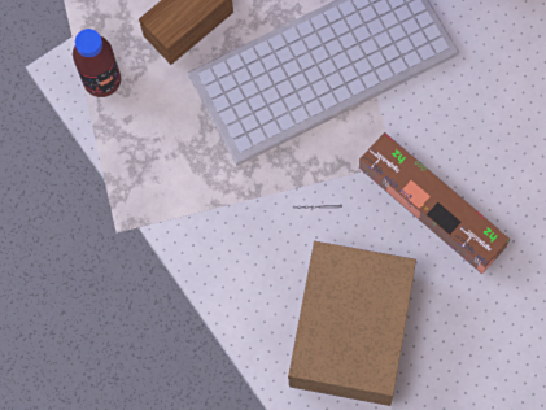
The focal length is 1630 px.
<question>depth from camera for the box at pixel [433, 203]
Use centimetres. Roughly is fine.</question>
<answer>187</answer>
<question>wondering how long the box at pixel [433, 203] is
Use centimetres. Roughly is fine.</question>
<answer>19</answer>
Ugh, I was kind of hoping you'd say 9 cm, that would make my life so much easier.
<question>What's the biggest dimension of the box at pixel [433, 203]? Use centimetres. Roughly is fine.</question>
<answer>19</answer>
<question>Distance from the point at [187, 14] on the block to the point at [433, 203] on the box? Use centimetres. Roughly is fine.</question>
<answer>37</answer>
